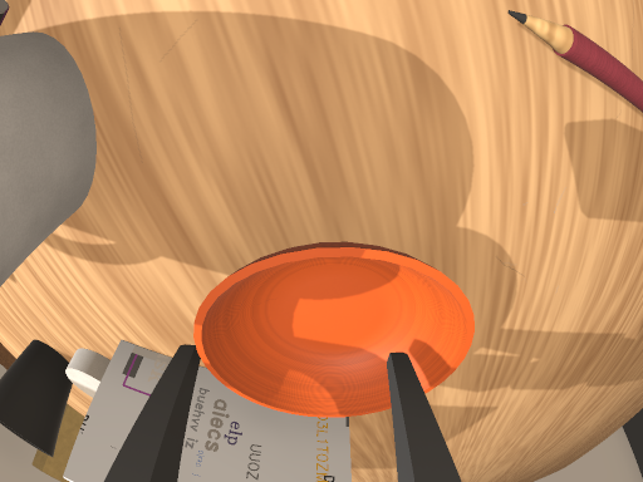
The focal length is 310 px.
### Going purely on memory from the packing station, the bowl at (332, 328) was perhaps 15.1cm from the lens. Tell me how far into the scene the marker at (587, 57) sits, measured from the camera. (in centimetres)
5.7cm.

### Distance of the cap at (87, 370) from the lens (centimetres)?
15.1cm.

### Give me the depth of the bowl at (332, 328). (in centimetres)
13.2cm.

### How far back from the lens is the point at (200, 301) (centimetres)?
13cm.

